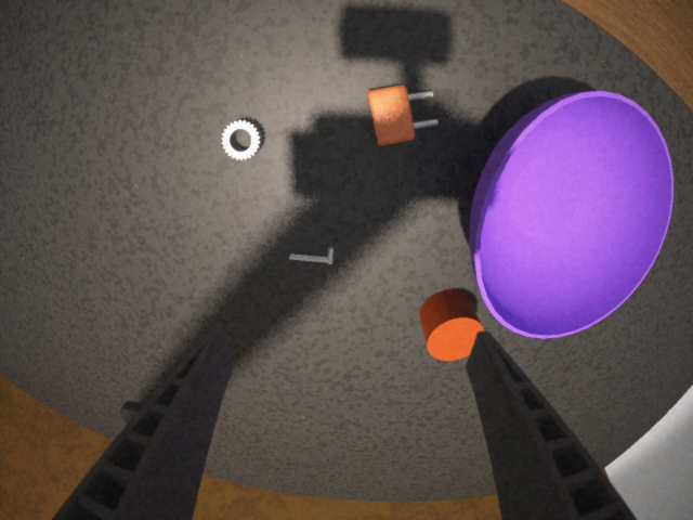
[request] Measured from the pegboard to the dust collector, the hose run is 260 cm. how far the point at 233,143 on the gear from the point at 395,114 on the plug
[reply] 11 cm or so.
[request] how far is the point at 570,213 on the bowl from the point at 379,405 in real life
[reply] approx 28.9 cm
